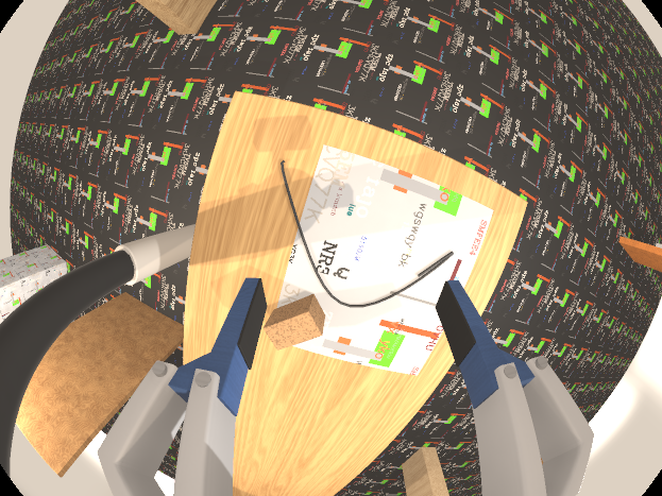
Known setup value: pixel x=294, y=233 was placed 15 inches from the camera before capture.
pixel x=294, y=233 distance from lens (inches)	15
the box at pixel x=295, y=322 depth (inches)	13.5
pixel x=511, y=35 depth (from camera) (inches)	30
